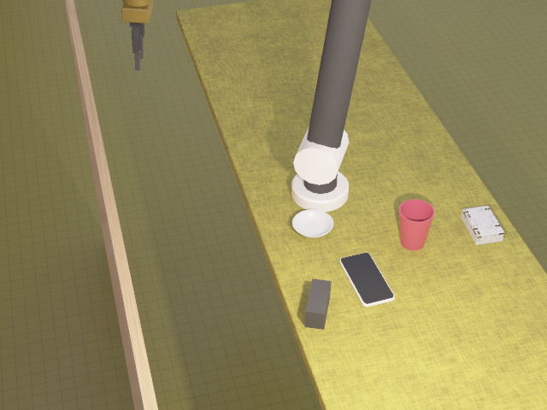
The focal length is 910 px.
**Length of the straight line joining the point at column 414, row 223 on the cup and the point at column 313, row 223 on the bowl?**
Around 25 centimeters, point to point.

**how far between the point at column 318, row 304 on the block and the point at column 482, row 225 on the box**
Around 45 centimeters.

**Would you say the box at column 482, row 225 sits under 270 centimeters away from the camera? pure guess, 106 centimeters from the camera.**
yes

